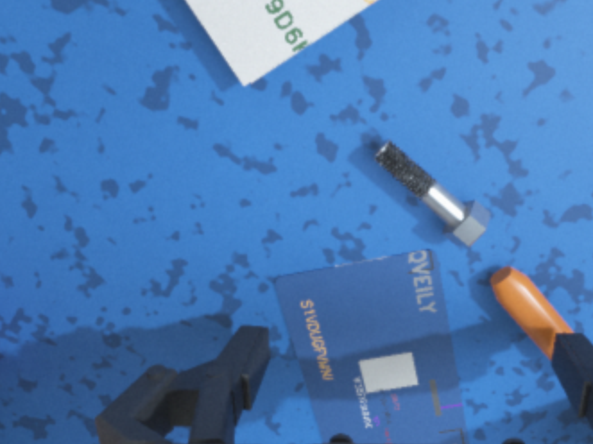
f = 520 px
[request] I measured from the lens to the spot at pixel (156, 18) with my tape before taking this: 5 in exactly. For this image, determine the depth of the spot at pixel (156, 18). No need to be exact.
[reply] 5 in, as you mentioned.
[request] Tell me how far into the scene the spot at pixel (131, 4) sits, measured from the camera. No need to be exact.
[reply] 5 in.
